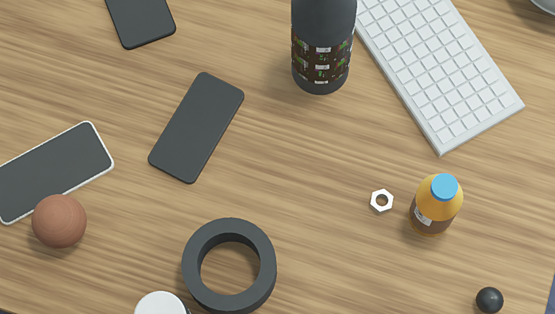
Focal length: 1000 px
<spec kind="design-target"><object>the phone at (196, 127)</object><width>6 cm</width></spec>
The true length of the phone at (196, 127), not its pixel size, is 14 cm.
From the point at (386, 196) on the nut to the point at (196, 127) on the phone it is 26 cm.
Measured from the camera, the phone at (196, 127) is 129 cm away.
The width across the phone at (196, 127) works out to 7 cm.
